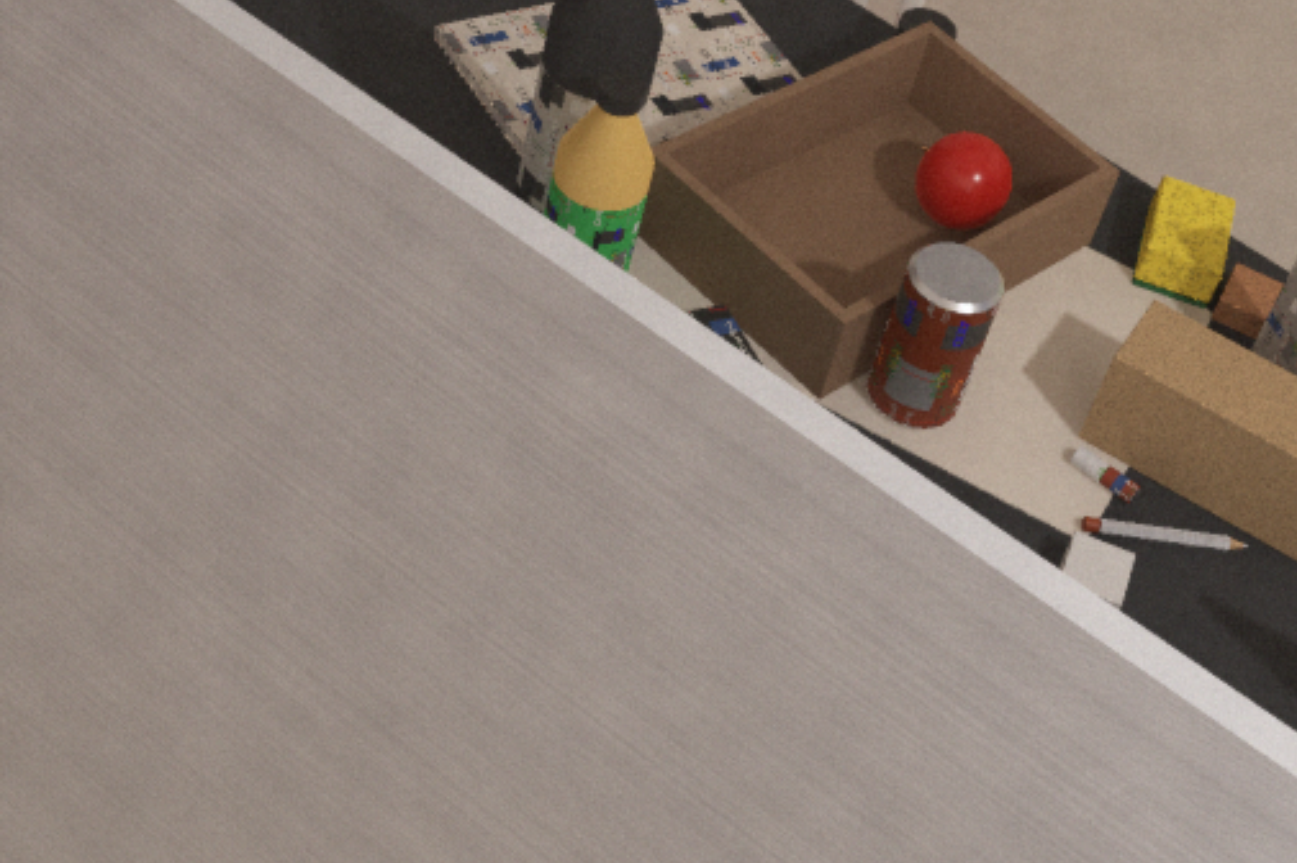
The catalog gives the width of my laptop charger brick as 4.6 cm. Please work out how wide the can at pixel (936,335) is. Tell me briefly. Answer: Just about 7 cm.
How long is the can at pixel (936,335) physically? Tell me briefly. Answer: Estimated 13 cm.
